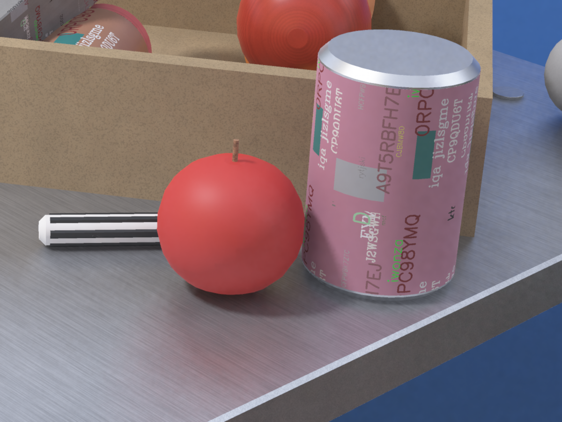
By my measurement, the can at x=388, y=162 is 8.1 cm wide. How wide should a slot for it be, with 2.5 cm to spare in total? 10.6 cm
